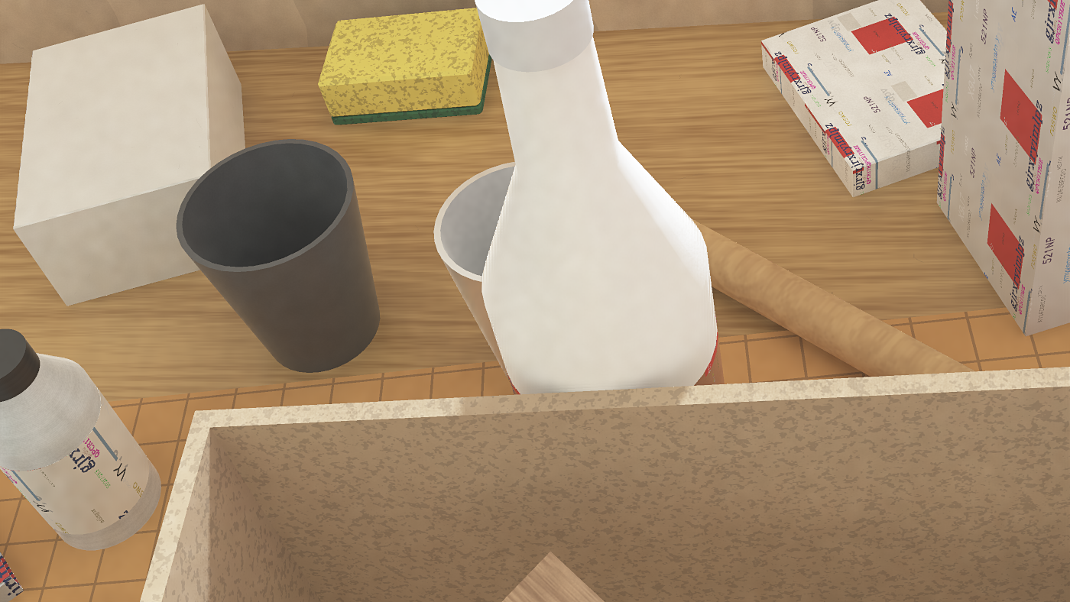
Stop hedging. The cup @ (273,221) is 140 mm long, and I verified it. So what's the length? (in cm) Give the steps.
Real span = 14.0 cm (as stated)
There's nothing to calculate: the length is 14.0 cm.
